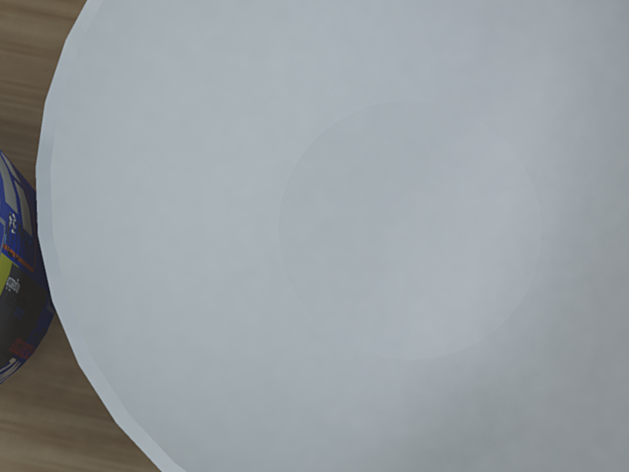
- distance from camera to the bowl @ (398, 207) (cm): 38.1
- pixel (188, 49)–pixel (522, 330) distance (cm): 10.4
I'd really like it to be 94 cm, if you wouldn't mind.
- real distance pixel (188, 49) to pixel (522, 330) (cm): 10.4
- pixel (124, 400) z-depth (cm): 31.6
